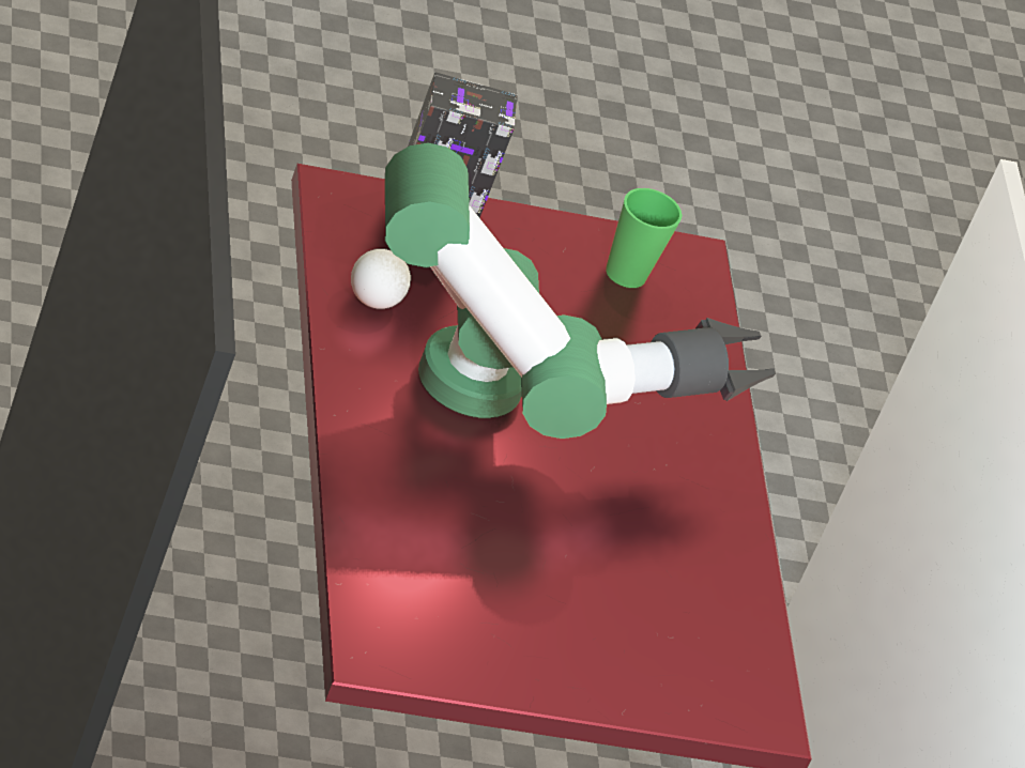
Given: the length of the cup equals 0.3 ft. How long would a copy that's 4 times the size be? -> It works out to 1.2 ft.
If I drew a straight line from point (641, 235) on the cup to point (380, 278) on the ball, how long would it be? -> I get 0.9 ft.
